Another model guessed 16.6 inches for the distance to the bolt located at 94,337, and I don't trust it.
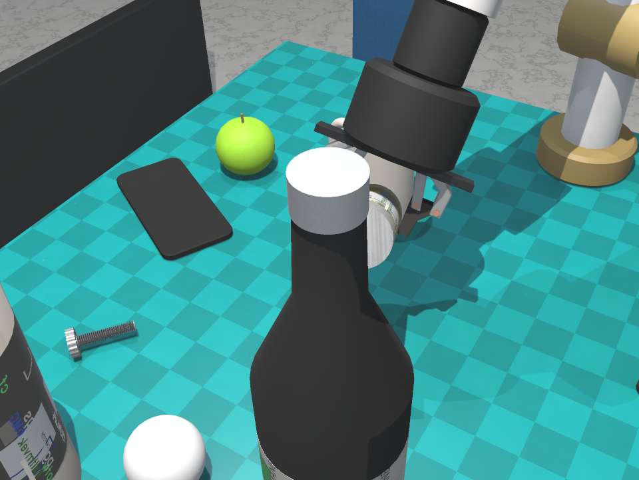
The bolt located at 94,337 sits 22.8 inches from the camera.
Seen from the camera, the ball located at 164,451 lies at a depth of 18 inches.
